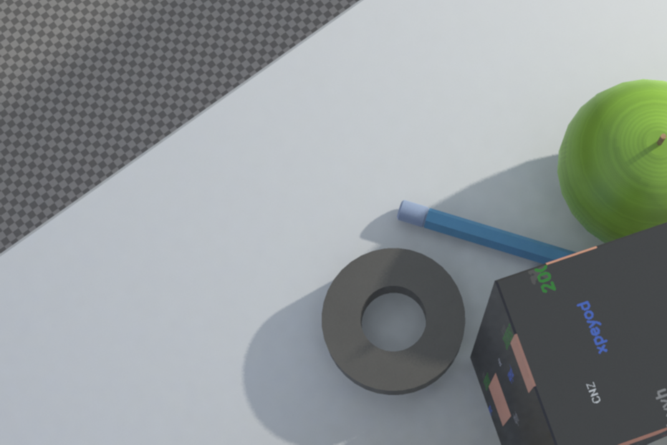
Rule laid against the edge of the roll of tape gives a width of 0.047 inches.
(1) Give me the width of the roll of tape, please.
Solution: About 2.7 inches, going by the photo. Is 0.047 inches a typo?
